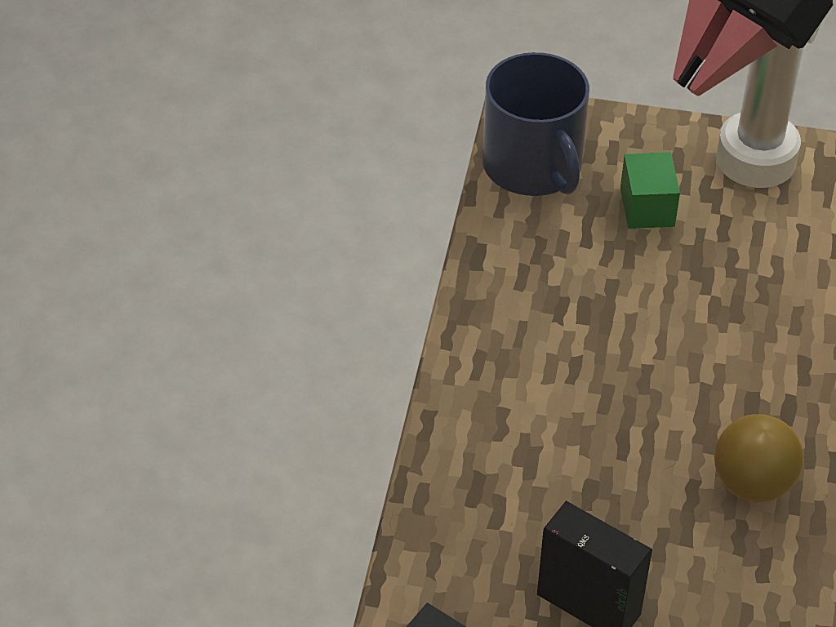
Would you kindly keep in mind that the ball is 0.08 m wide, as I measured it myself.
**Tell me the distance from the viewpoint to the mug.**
Around 2.02 m

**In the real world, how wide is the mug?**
Around 0.11 m

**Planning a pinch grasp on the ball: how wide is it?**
0.08 m

